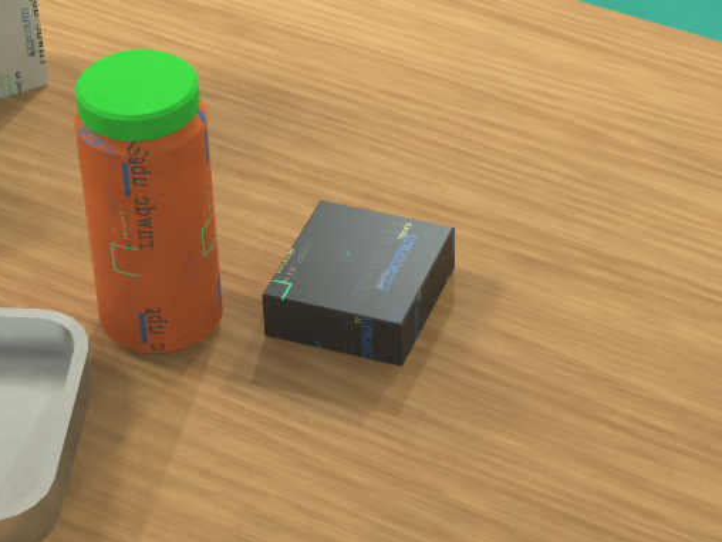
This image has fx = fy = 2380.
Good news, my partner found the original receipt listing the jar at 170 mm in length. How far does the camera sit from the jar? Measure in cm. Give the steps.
Actual span ≈ 17.0 cm (your figure)
Endpoints: (131, 49), (169, 352)
Span in pixels = sqrt((169 - 131)^2 + (352 - 49)^2) = 305 px
Depth = focal length * actual span / span in pixels = 2380 * 17.0 / 305 = 132.7 cm
